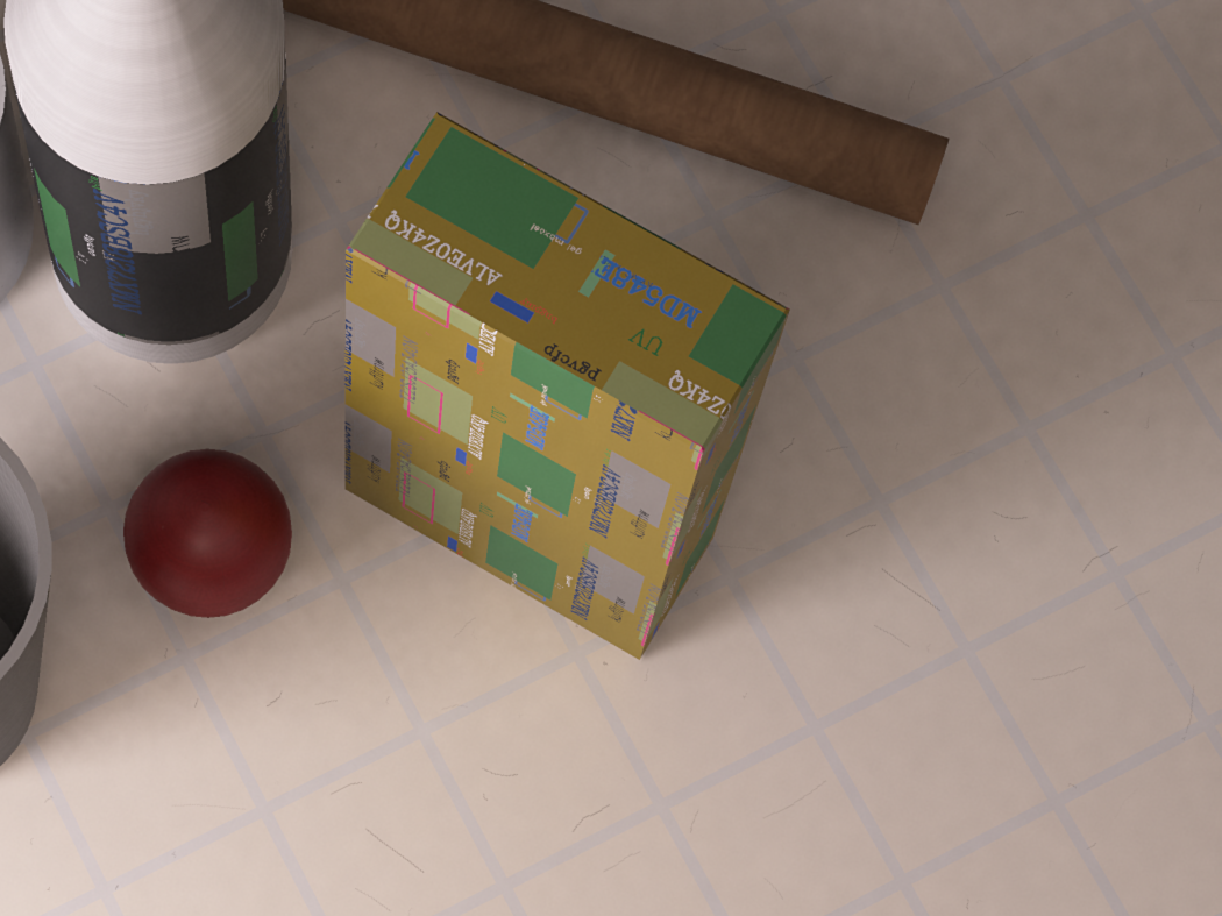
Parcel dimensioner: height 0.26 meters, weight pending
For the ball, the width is 0.043 meters.
